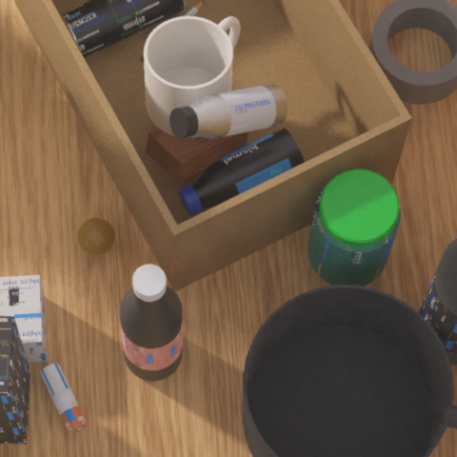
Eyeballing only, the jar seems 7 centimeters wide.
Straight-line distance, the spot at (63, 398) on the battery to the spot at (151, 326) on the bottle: 17 centimeters.
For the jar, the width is 8 centimeters.
